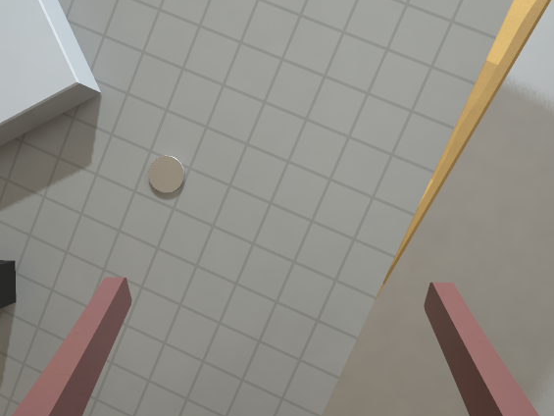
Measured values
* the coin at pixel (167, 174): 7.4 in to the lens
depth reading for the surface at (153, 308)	7.7 in
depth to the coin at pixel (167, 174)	7.4 in
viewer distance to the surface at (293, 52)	7.2 in
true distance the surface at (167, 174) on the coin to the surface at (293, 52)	3.4 in
